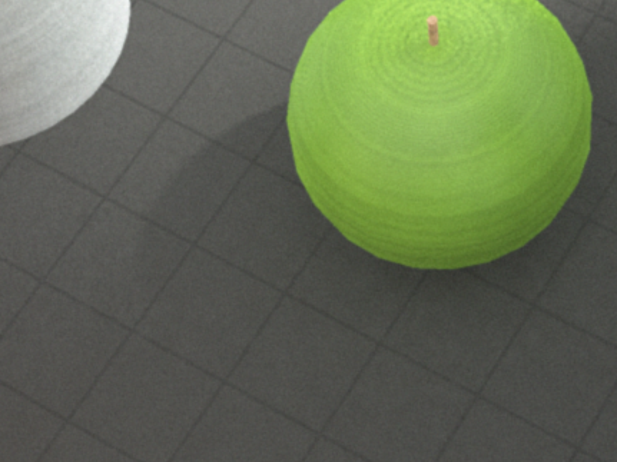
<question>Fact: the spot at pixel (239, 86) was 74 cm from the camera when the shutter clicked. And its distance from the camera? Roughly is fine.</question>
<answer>74 cm.</answer>
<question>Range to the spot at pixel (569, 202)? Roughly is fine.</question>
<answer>About 71 cm.</answer>
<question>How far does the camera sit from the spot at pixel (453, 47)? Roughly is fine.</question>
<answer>About 63 cm.</answer>
